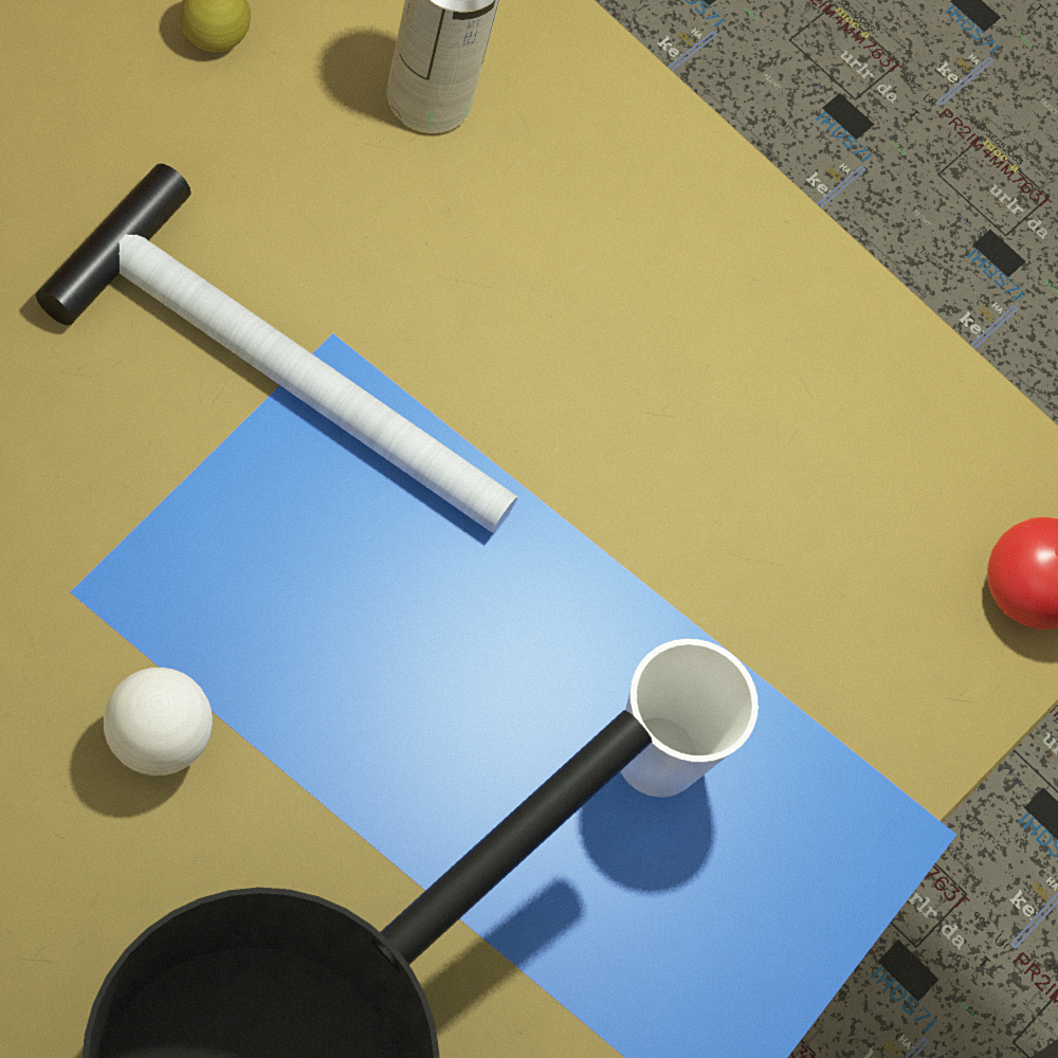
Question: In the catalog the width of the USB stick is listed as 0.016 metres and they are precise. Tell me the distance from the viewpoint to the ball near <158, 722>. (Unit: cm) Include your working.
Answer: True span ≈ 5.6 cm
Endpoints: (119, 759), (196, 683)
Span in the image = √((196 − 119)² + (759 − 683)²) = 108 px
Focal length ≈ 2570 px
Distance from the camera = focal length × true span ÷ span in the image = 2570 × 5.6 ÷ 108 = 133.3 cm
